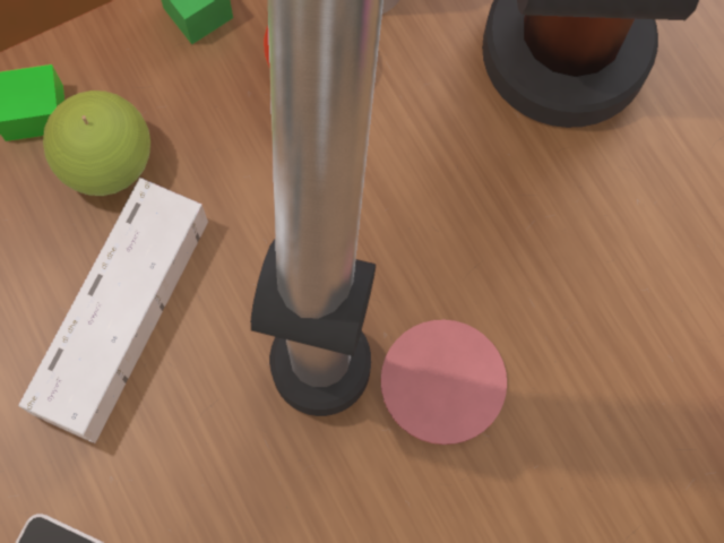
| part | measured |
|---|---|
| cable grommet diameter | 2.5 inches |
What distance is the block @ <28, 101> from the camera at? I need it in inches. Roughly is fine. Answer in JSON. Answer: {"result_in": 33}
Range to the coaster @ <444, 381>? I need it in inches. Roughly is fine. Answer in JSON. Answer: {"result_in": 32}
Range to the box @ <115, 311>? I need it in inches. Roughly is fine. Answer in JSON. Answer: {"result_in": 31}
